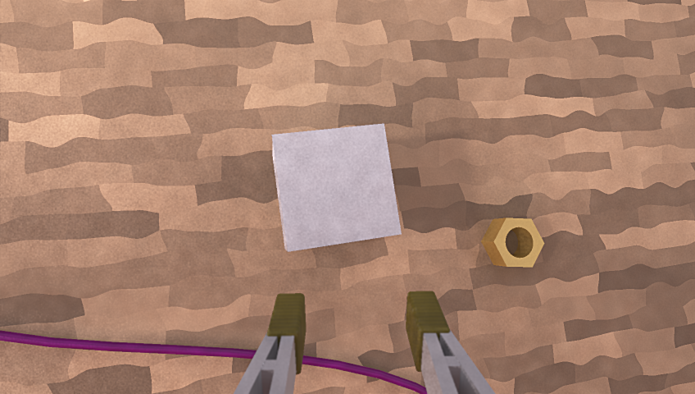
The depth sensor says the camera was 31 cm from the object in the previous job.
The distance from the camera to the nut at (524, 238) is 22 cm.
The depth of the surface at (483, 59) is 23.5 cm.
